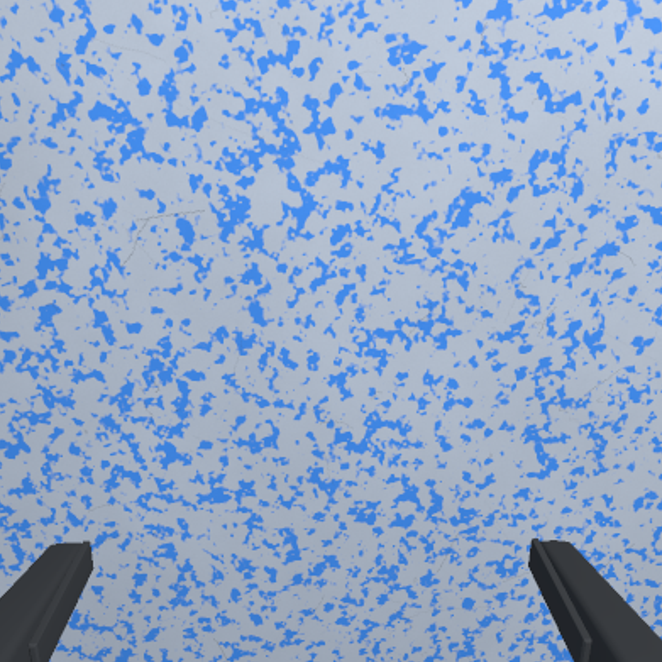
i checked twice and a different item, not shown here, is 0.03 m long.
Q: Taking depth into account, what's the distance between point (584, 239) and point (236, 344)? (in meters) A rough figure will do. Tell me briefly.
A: 0.12 m or so.
